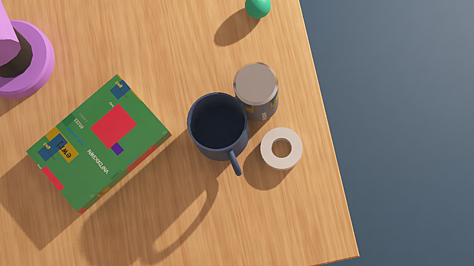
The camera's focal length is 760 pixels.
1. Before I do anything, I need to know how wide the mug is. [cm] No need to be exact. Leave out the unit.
9
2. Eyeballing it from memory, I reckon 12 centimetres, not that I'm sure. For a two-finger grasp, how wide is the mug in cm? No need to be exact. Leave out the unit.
9
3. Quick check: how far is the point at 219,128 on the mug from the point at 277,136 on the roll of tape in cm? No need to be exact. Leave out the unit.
10
